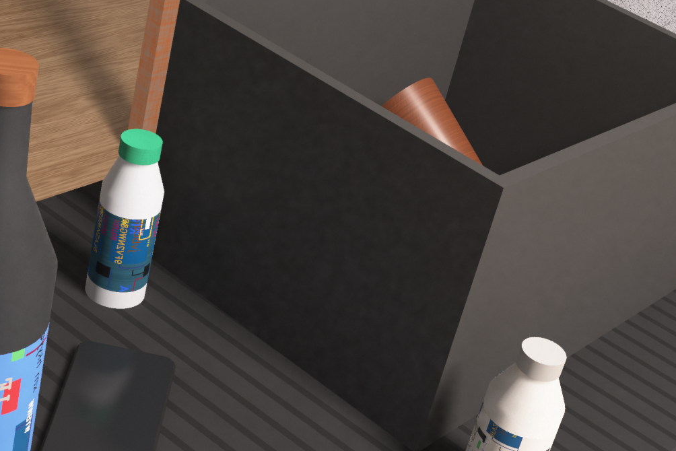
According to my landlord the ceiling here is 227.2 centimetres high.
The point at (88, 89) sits 296 centimetres from the camera.
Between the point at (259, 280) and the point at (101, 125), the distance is 188.9 centimetres.
